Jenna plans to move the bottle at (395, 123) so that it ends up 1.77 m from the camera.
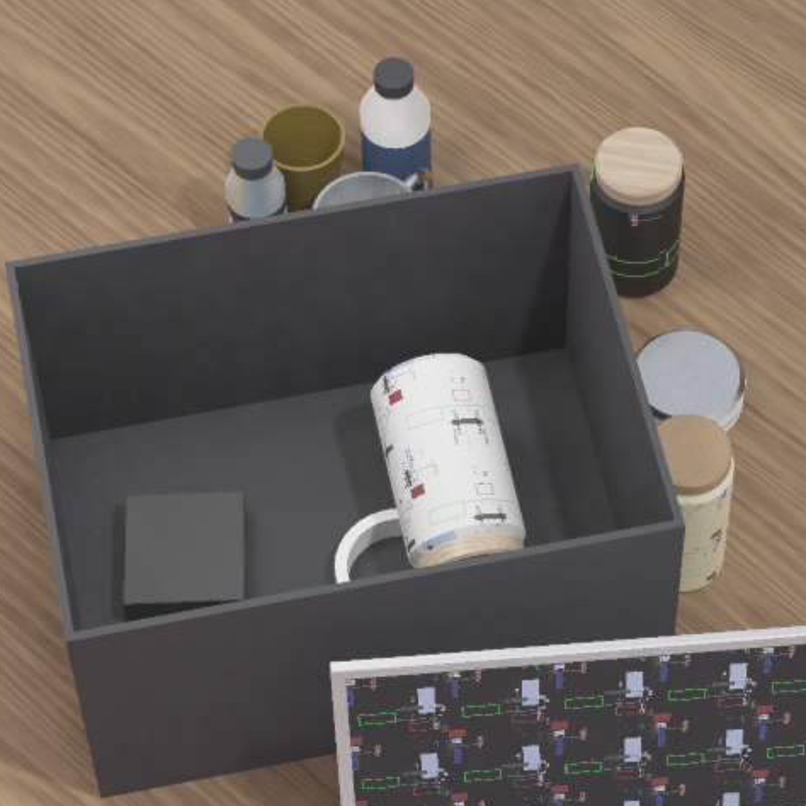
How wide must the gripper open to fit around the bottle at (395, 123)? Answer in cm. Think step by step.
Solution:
Distance from the camera ≈ 237.6 cm
Edge pixels: (360, 121), (430, 118)
Size in the image = √((430 - 360)² + (121 - 118)²) = 70 px
Focal length ≈ 3180 px
Physical size = distance from the camera × size in the image / focal length = 237.6 × 70 / 3180 = 5.2 cm
